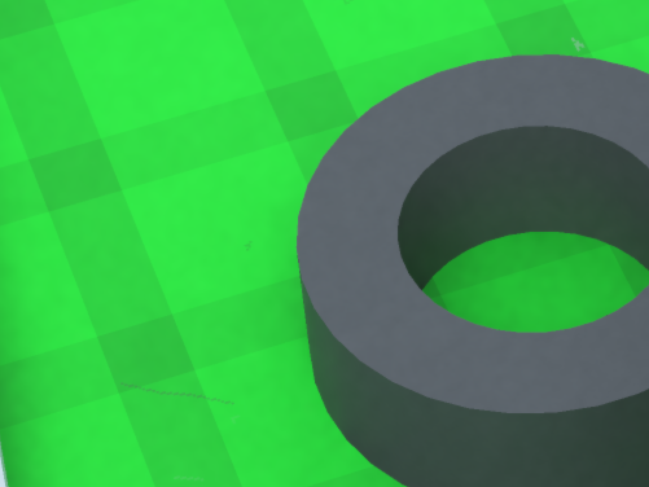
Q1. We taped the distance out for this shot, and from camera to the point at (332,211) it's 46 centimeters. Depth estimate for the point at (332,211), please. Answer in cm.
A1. 46 centimeters

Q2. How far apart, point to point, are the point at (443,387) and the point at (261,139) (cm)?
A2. approximately 6.4 centimeters

